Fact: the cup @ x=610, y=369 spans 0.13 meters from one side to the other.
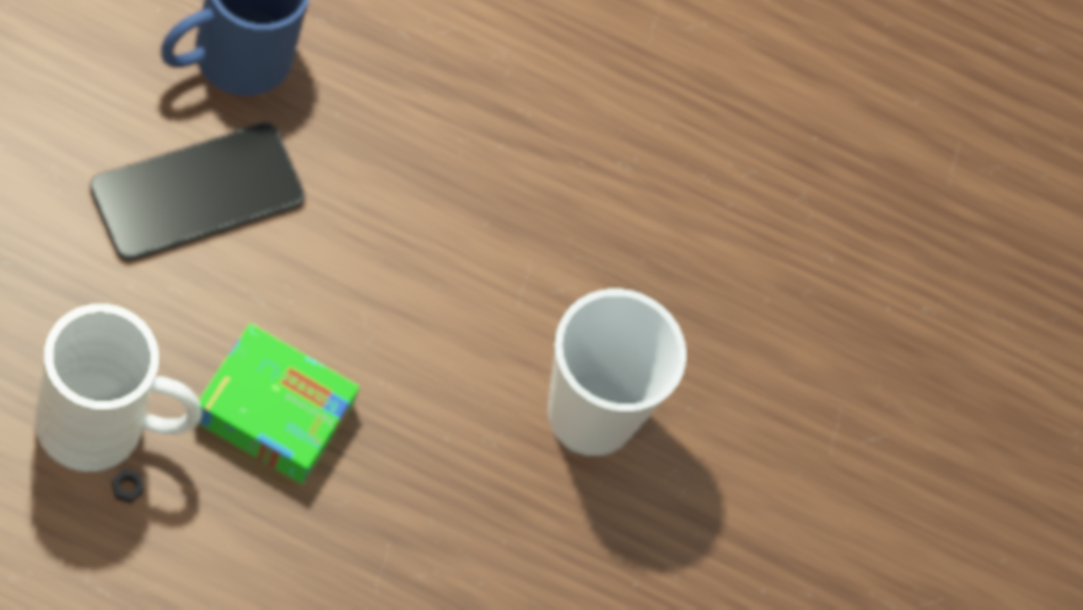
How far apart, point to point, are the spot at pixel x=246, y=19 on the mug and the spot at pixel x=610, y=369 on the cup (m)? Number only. 0.42
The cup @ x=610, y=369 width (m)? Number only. 0.13
